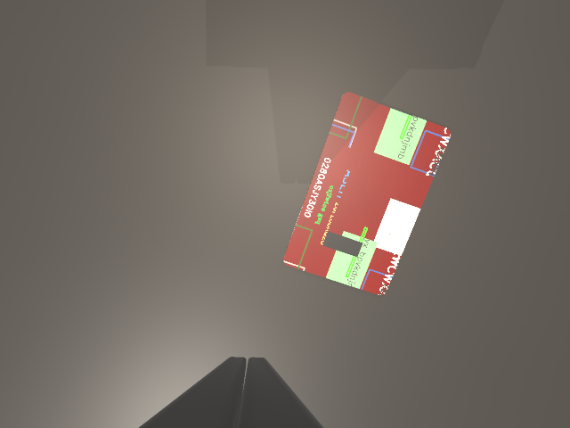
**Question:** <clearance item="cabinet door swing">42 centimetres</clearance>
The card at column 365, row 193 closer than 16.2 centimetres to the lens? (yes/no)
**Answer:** No

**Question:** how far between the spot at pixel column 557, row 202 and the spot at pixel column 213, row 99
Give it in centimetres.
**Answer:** 17.1 centimetres

